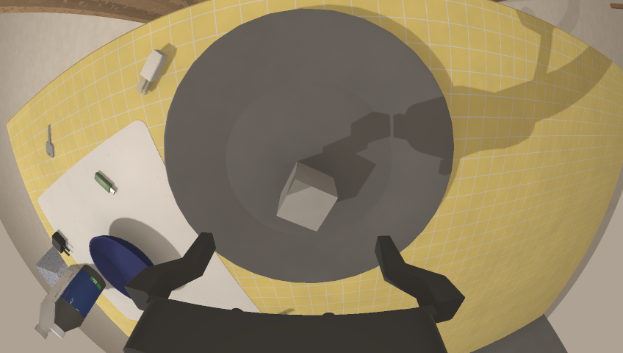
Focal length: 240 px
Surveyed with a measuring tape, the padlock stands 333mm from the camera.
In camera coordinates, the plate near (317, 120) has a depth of 187mm.
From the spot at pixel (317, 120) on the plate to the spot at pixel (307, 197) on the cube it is 62mm.
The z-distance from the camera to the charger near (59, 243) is 244mm.
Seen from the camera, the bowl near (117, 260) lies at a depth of 261mm.
